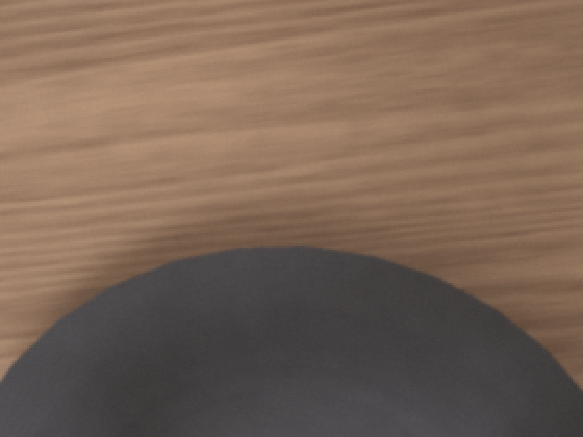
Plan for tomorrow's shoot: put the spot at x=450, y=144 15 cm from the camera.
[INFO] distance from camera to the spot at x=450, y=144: 14.9 cm
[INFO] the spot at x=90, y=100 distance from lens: 15.7 cm
